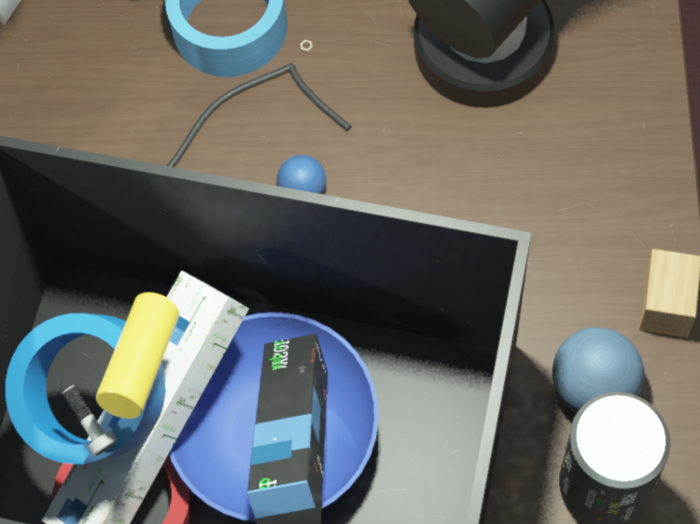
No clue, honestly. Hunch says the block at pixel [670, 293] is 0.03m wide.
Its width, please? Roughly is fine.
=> 0.04m
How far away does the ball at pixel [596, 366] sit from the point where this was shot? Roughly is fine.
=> 1.2m
